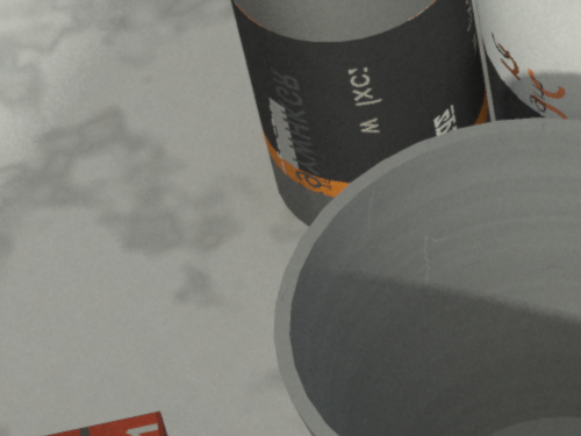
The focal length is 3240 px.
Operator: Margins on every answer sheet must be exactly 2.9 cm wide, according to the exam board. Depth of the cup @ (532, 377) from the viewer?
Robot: 66.3 cm
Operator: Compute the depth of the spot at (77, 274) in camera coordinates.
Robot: 72.1 cm
